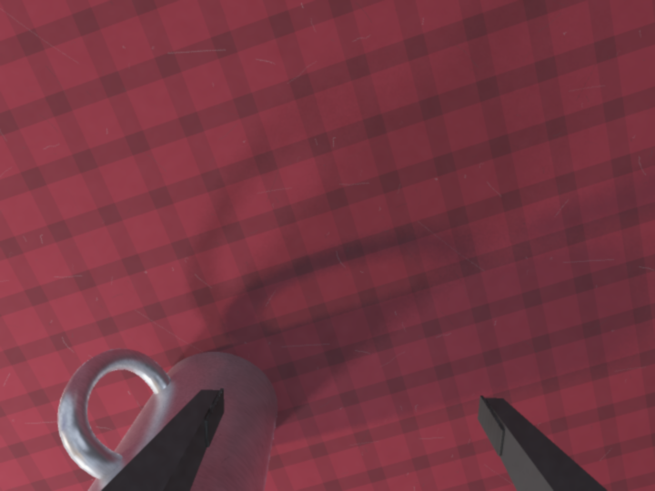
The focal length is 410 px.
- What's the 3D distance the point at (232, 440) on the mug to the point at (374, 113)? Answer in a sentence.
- The point at (232, 440) on the mug and the point at (374, 113) are 6.6 inches apart.
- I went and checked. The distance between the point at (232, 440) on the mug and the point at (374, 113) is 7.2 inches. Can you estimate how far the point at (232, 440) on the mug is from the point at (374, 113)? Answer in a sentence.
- The vector from the point at (232, 440) on the mug to the point at (374, 113) has a length of 7.2 inches.
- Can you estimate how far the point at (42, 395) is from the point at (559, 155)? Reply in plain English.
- Straight-line distance, the point at (559, 155) to the point at (42, 395): 13.8 inches.
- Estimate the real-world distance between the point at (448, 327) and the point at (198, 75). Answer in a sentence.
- The vector from the point at (448, 327) to the point at (198, 75) has a length of 8.1 inches.
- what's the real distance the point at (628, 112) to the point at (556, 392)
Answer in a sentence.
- From the point at (628, 112) to the point at (556, 392) it is 6.9 inches.
